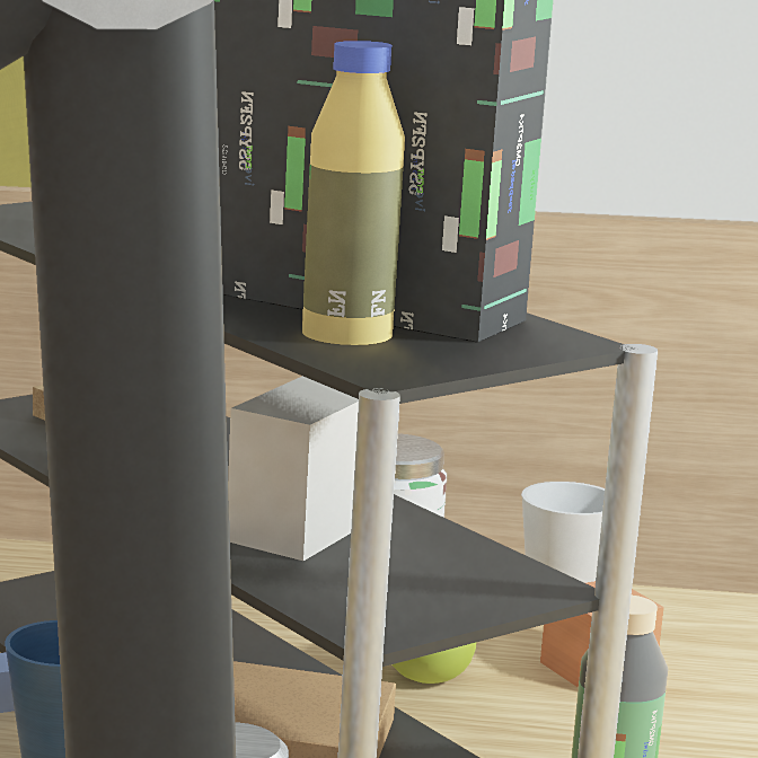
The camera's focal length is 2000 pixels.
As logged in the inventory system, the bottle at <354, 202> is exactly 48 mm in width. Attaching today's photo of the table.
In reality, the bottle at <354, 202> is 48 mm wide.
